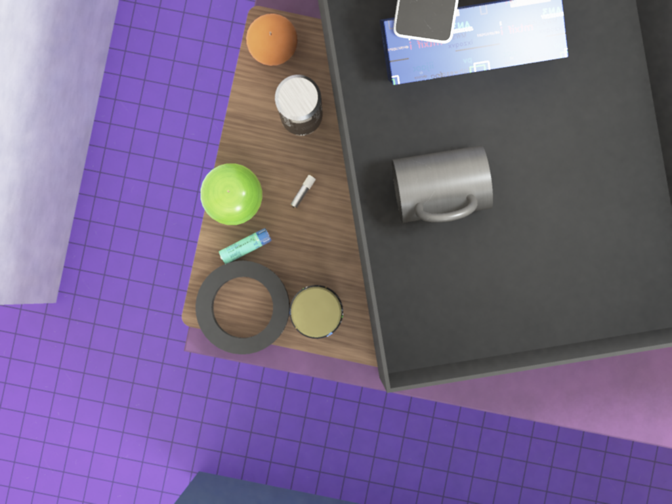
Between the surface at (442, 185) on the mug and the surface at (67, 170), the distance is 0.9 m.
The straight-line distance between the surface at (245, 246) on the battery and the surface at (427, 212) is 0.2 m.
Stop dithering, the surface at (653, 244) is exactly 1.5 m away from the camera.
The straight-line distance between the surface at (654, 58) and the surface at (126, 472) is 1.3 m.
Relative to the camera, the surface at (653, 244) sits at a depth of 1.5 m.
